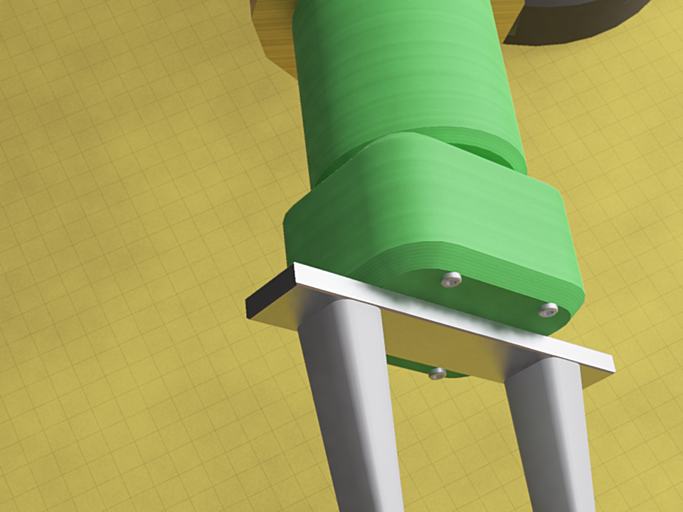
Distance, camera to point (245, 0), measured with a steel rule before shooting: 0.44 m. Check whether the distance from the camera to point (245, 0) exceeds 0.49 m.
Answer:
No.
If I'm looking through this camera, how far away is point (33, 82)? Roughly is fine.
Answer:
0.42 m.
